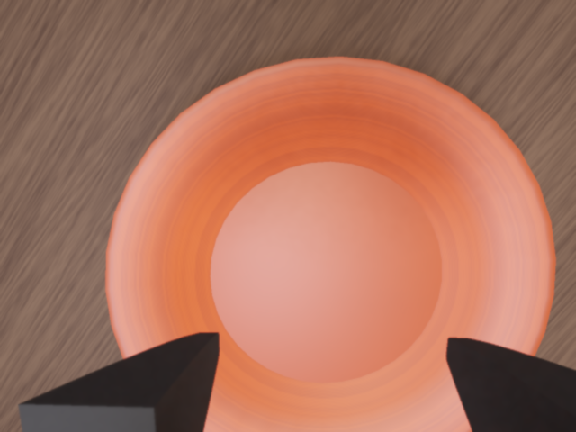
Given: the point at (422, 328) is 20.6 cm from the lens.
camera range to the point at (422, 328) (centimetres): 20.6
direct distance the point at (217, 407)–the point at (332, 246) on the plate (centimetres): 9.6
